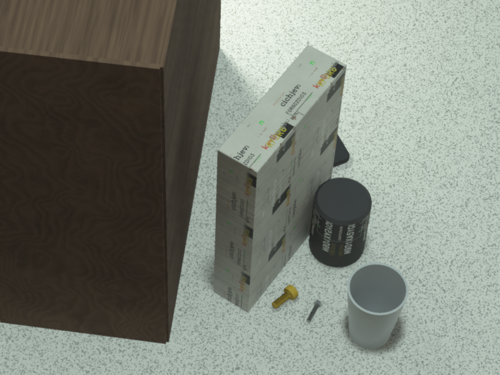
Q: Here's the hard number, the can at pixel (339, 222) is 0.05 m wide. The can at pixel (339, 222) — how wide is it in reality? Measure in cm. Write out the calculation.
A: Actual size ≈ 5.0 cm (as stated)
So the width is 5.0 cm.
